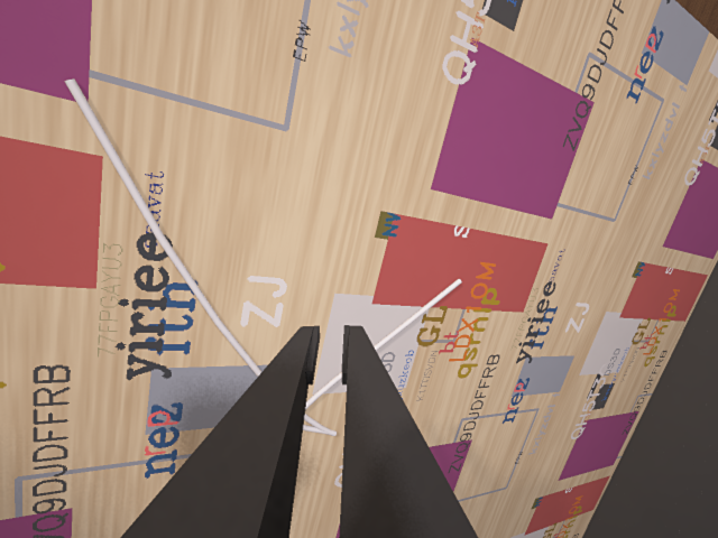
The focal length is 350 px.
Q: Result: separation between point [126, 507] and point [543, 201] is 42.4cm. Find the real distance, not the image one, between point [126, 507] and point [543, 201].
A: 42.4cm.
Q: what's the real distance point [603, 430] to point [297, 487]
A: Approximately 48.8cm.
